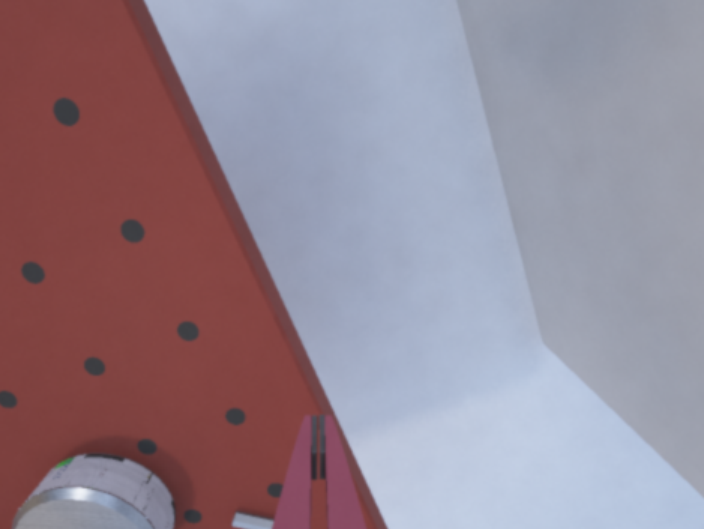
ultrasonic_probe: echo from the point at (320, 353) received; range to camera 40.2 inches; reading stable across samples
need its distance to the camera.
40.2 inches.
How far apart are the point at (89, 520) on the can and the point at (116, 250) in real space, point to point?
6.1 inches.
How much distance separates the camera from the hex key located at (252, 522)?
10.5 inches.
